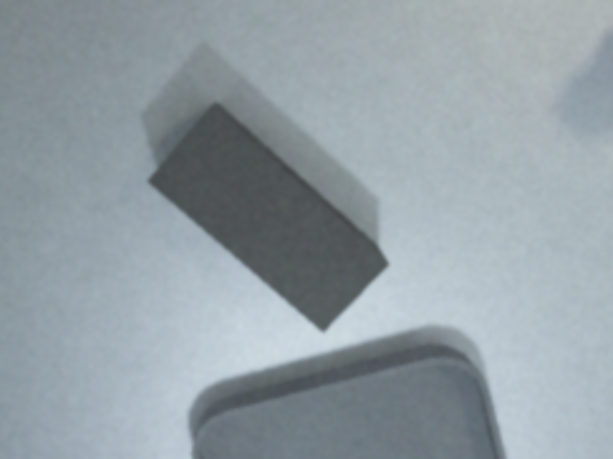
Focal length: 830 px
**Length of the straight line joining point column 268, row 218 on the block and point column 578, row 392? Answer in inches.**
7 inches.

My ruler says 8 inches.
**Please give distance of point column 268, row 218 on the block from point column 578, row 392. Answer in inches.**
8 inches.

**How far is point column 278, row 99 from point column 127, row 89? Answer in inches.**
3 inches.

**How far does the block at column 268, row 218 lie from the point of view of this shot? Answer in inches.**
16 inches.

